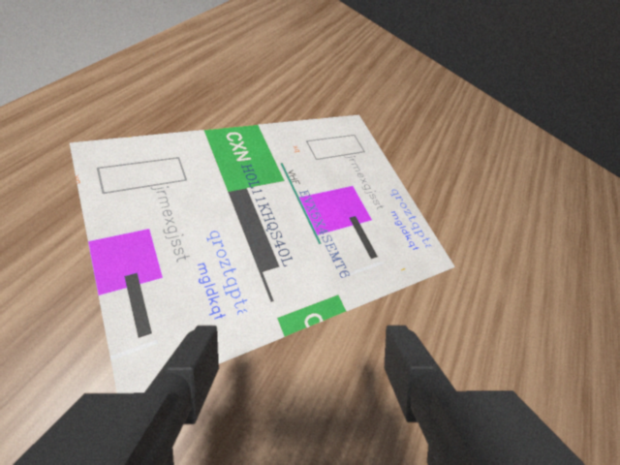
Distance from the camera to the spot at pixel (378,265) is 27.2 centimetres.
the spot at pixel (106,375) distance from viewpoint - 18.4 centimetres
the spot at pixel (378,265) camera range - 27.2 centimetres
